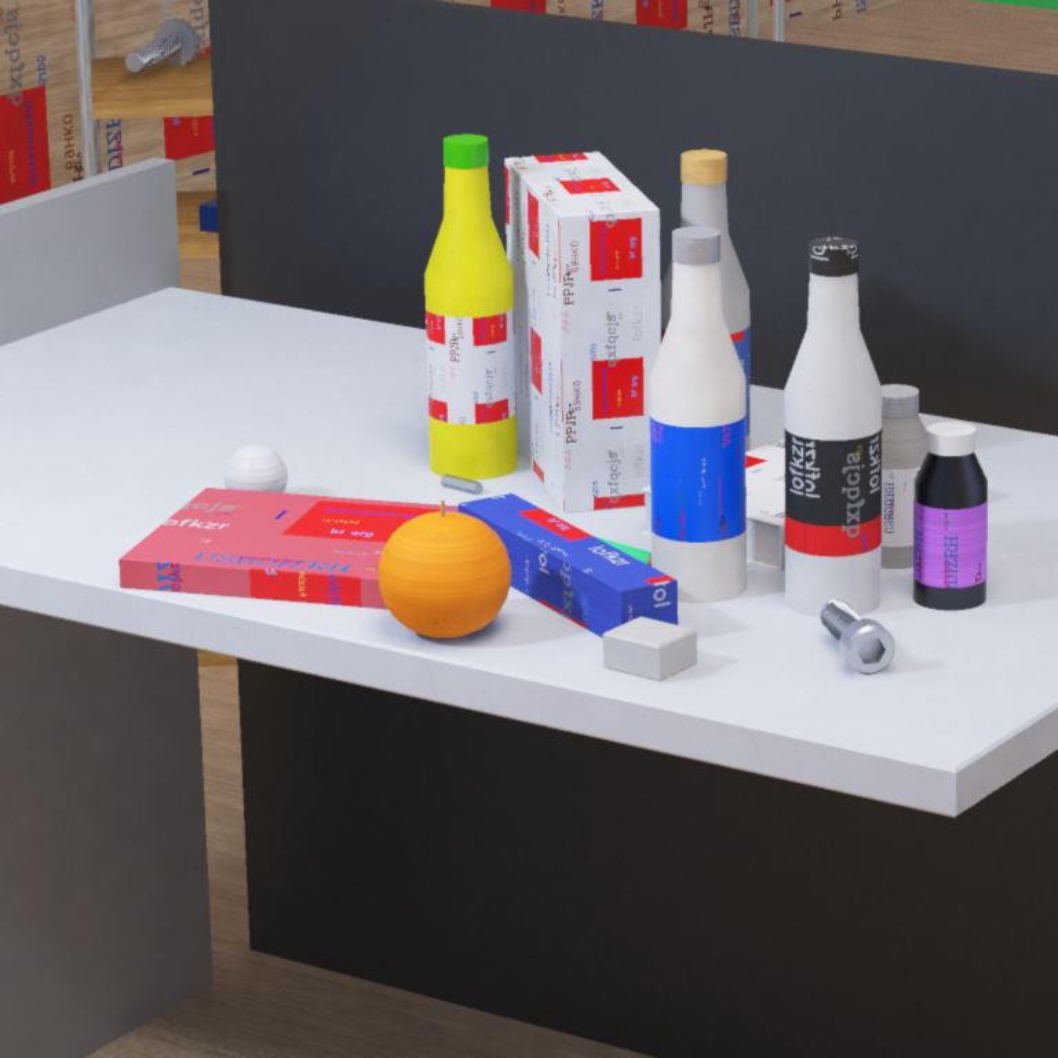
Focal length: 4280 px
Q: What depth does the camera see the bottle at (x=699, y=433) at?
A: About 8.7 ft
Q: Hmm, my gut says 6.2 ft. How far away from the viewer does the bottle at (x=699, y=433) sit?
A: About 8.7 ft
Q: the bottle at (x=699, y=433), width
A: About 0.2 ft
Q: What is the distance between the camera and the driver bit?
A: About 9.5 ft
